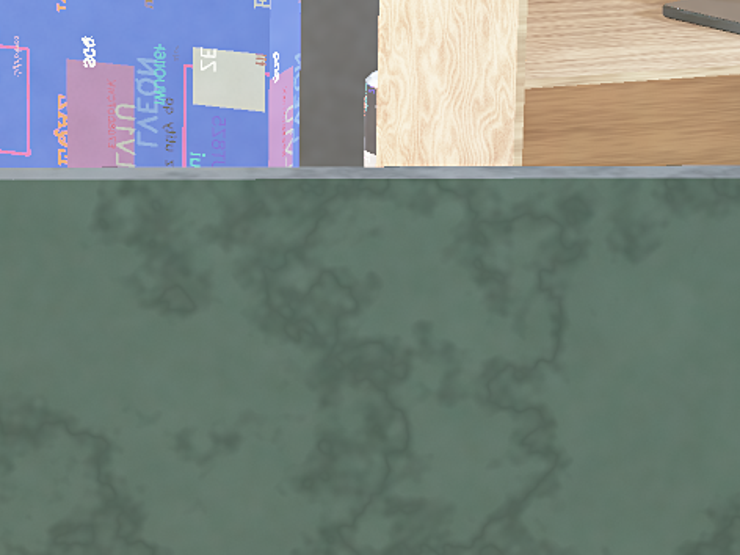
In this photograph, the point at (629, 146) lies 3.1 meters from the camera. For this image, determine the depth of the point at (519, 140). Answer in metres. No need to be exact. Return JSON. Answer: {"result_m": 2.7}
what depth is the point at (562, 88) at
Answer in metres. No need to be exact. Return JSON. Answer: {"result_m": 3.1}
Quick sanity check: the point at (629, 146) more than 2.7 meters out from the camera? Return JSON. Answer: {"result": true}
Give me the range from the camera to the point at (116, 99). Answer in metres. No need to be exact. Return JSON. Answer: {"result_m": 2.6}
